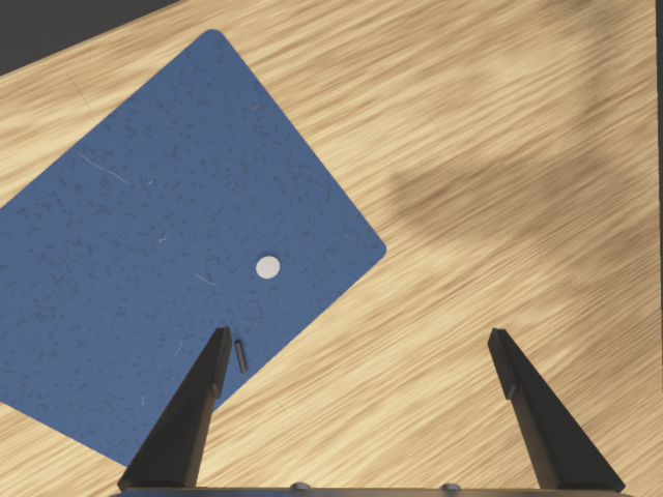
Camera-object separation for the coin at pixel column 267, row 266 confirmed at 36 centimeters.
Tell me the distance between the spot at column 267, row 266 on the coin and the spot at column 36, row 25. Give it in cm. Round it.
97

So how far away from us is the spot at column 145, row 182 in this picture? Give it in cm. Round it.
31

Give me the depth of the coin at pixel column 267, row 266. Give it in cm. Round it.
36

